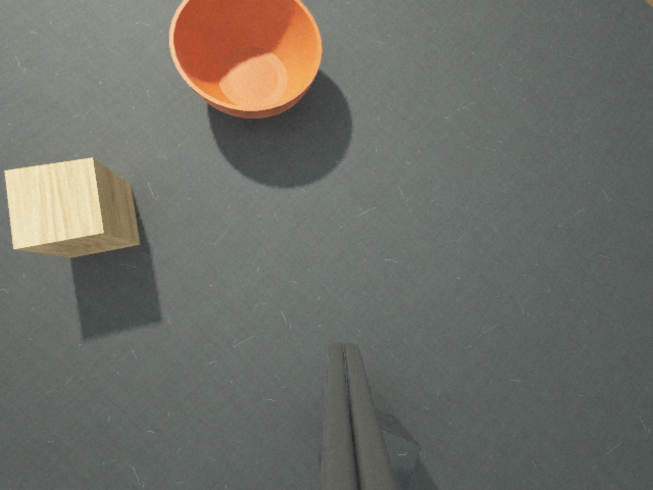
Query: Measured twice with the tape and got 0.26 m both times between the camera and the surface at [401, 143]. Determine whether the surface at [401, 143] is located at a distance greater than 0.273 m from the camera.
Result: no
